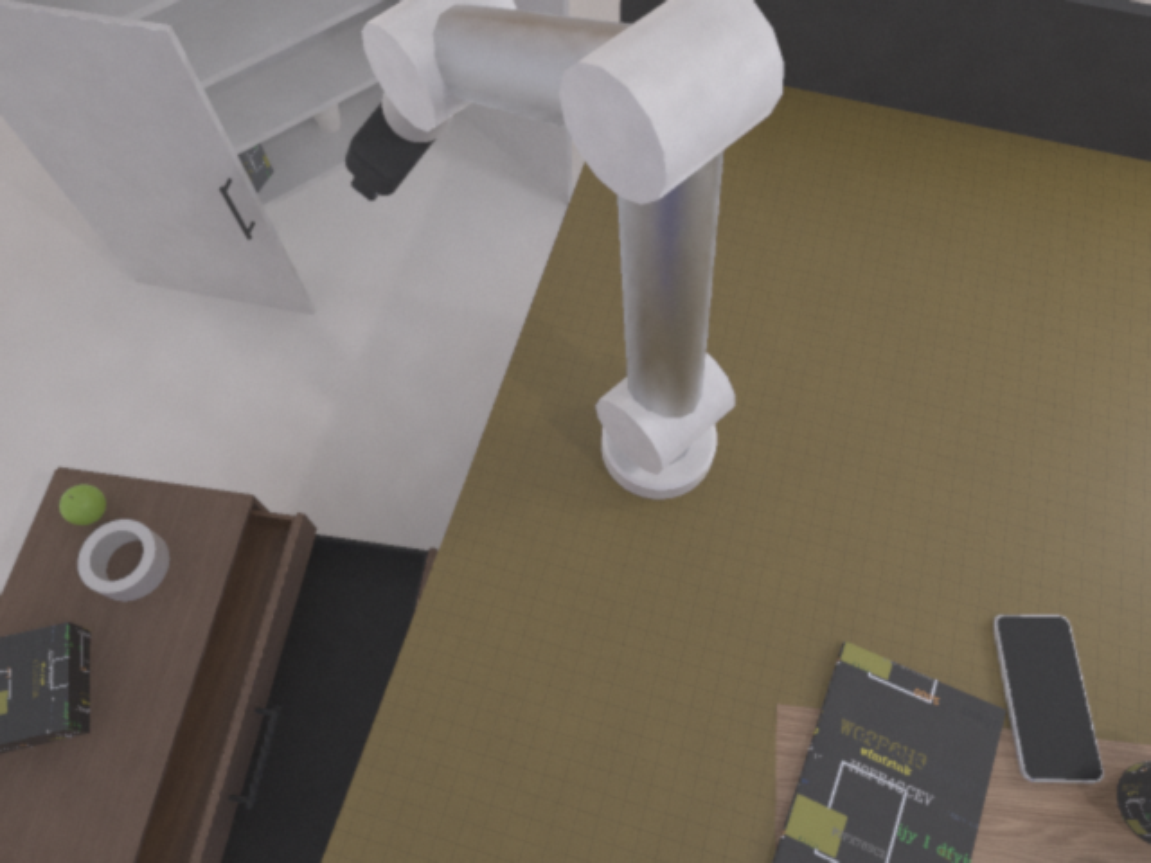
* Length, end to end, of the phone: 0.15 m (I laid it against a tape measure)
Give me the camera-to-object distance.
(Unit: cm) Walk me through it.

Physical size ≈ 15.0 cm (from the question)
Endpoints: (1030, 615), (1063, 780)
Size in pixels = sqrt((1063 - 1030)^2 + (780 - 615)^2) = 168 px
Focal length ≈ 870 px
Depth = focal length * physical size / size in pixels = 870 * 15.0 / 168 = 77.7 cm
